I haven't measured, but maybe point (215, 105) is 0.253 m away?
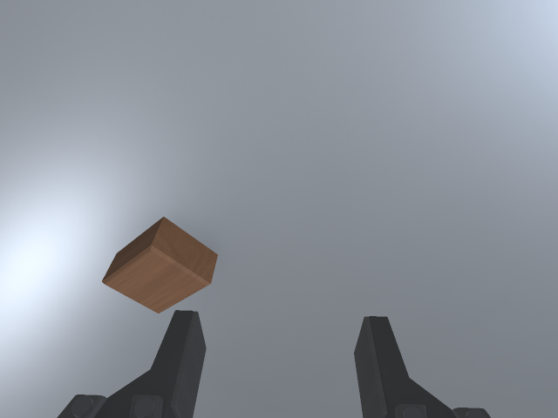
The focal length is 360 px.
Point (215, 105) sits 0.115 m from the camera.
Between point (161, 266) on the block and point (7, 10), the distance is 0.093 m.
